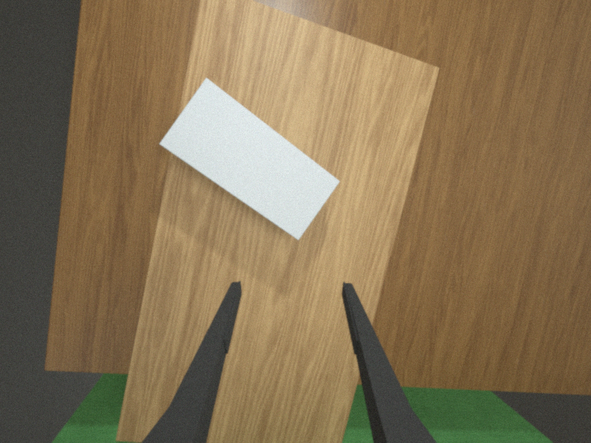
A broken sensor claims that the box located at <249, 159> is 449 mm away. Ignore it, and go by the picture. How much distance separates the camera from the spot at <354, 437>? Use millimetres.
The camera sees the spot at <354, 437> at a depth of 608 mm.
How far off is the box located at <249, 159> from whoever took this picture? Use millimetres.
The depth of the box located at <249, 159> is 356 mm.
